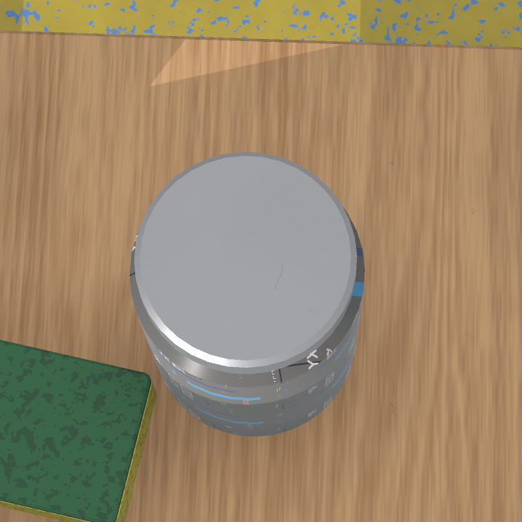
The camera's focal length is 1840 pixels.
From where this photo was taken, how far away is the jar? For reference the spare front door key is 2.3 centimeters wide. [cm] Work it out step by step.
Actual size ~ 7.7 cm
Opposite edges: (130, 277), (360, 309)
Size in the image = sqrt((360 - 130)**2 + (309 - 277)**2) = 232 px
Depth = focal length * actual size / size in the image = 1840 * 7.7 / 232 = 61.1 cm
